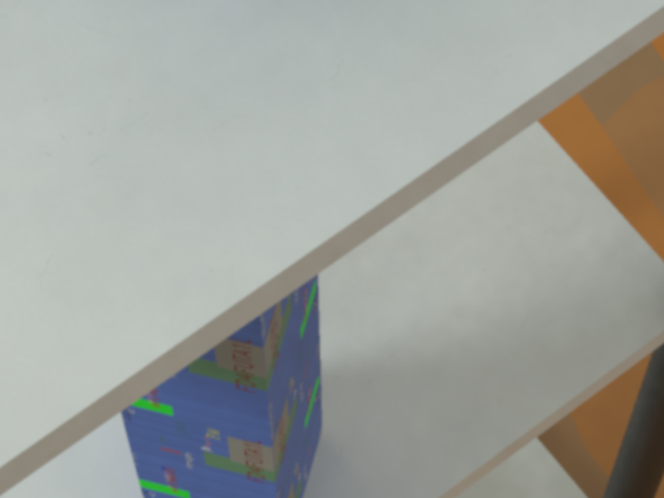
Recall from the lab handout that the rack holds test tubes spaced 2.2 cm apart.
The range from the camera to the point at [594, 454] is 93.8 cm.
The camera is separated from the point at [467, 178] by 71.2 cm.
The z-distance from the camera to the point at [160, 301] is 43.7 cm.
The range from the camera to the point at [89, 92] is 45.6 cm.
